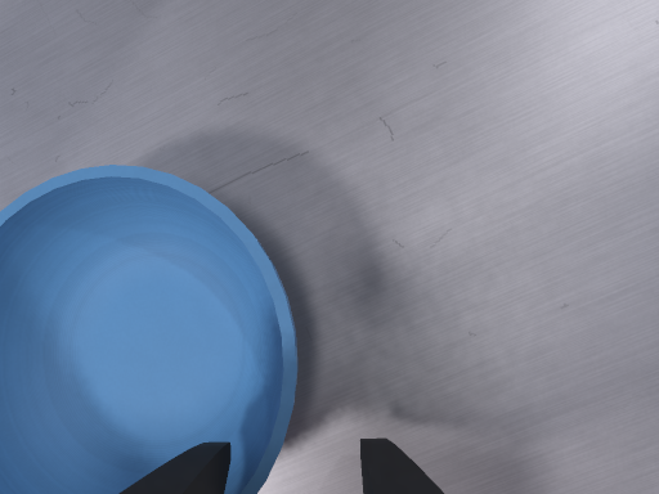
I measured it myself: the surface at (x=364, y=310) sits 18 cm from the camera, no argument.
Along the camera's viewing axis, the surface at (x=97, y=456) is 18 cm out.
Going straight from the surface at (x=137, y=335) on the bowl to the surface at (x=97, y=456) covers 5 cm.
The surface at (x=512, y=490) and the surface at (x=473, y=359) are 5 cm apart.
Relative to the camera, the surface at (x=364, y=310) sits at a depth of 18 cm.
